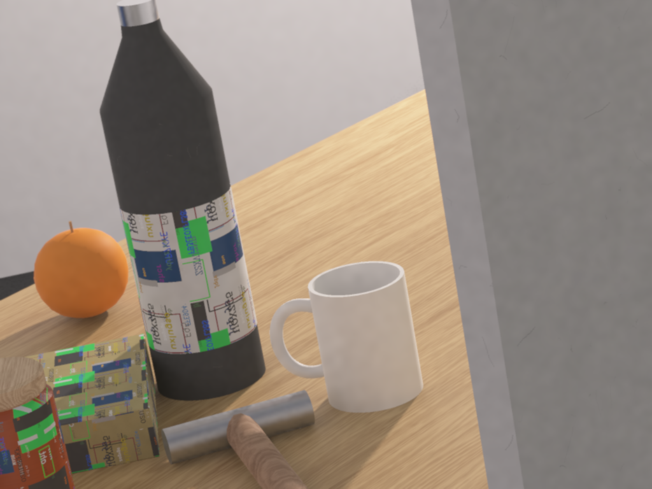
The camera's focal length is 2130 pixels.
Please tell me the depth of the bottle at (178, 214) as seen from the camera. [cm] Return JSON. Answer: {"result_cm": 161.3}
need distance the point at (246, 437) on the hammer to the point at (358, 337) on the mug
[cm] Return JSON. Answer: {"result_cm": 11.7}
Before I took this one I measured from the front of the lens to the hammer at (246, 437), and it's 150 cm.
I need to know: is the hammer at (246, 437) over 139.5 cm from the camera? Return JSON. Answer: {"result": true}
